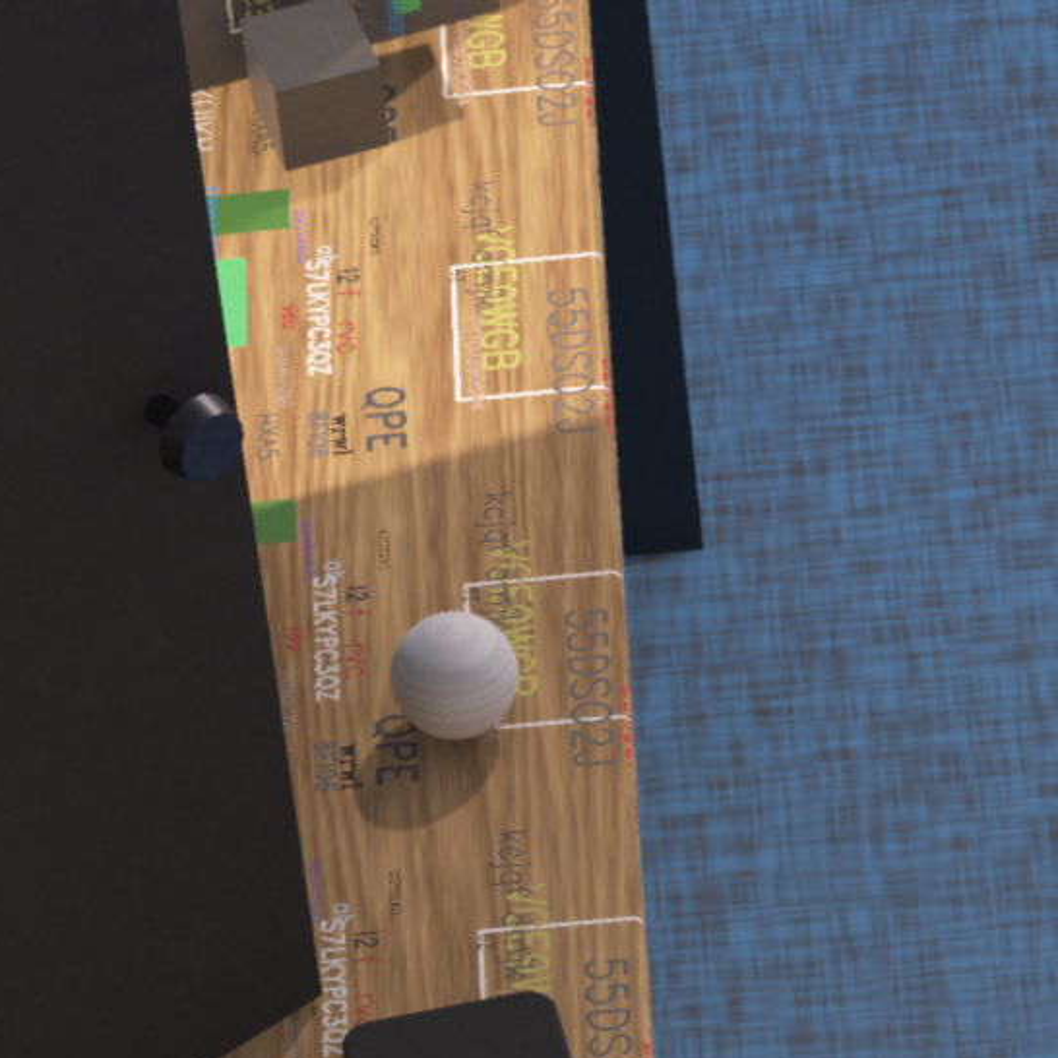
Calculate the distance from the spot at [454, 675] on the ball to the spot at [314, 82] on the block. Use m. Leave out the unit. 0.34
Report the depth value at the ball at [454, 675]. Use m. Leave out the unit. 3.05
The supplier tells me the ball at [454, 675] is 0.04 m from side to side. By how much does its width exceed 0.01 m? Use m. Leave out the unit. 0.03
